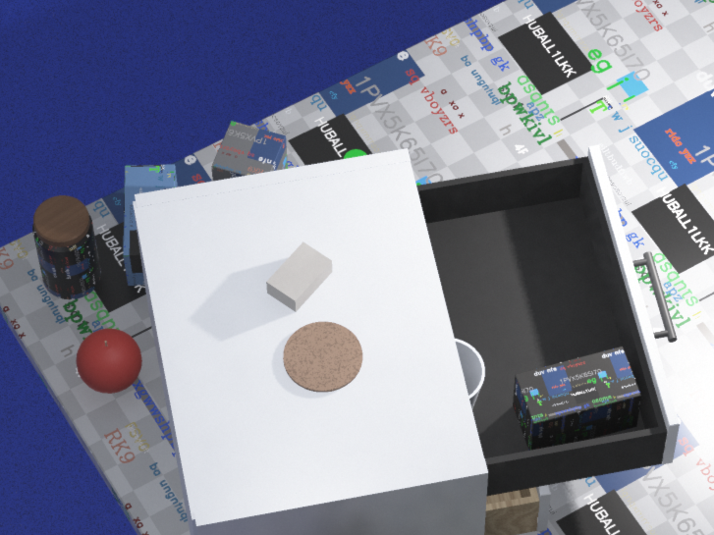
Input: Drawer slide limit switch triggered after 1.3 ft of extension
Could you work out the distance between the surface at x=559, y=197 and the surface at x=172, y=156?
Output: roughly 4 ft
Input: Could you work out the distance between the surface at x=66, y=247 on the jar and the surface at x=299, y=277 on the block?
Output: Estimated: 1 ft.
